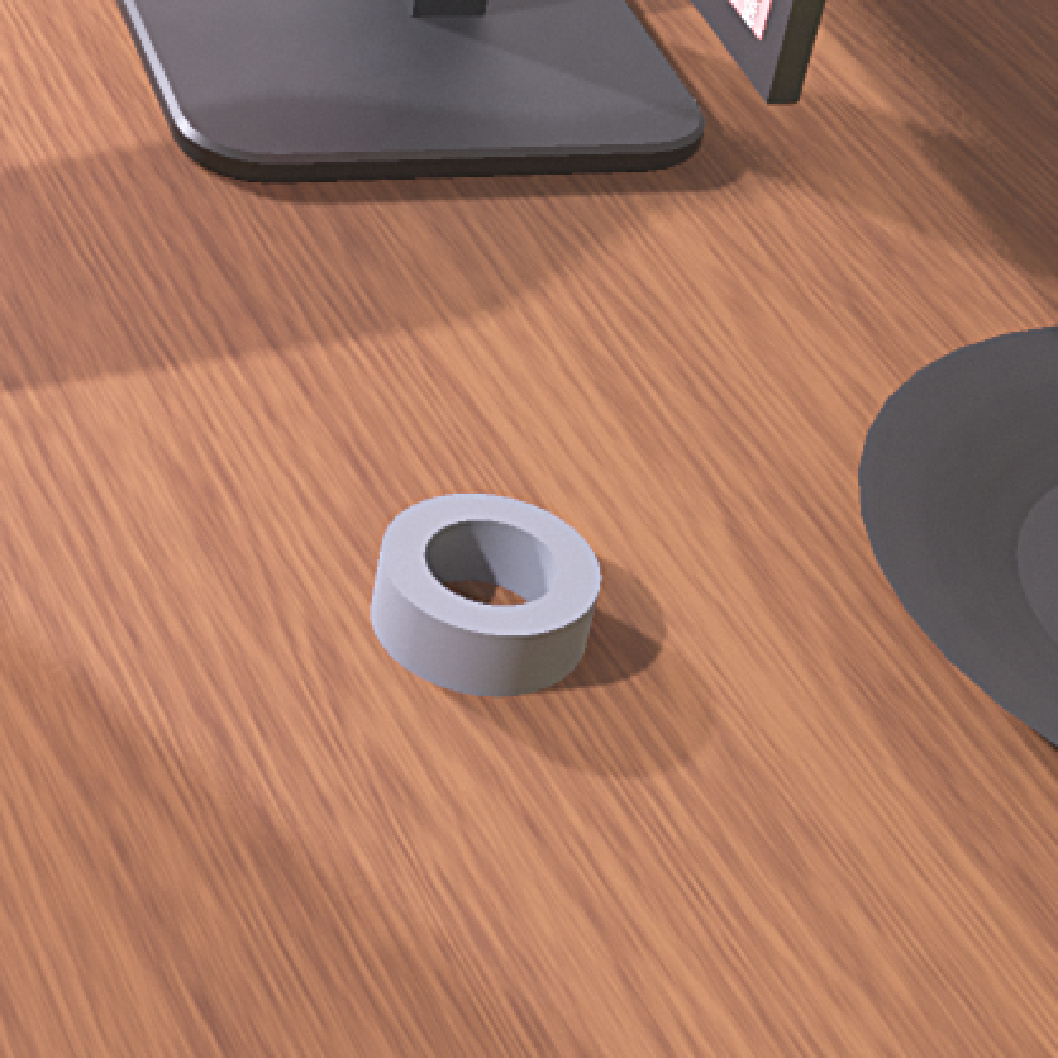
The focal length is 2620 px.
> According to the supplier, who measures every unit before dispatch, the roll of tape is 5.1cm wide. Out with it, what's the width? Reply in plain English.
That's given as 5.1cm.
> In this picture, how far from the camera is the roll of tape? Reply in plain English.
64.2cm from the camera.
